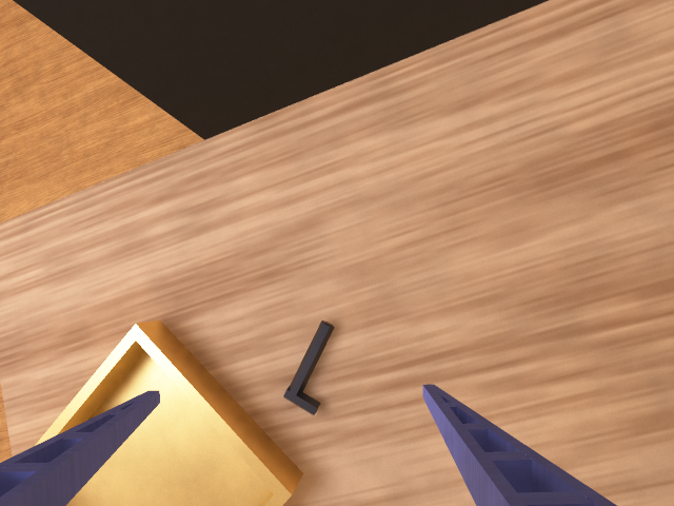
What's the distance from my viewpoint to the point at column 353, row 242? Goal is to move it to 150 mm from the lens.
248 mm

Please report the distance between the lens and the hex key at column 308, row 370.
237 mm

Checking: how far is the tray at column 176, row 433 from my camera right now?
257 mm

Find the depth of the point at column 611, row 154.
223 mm

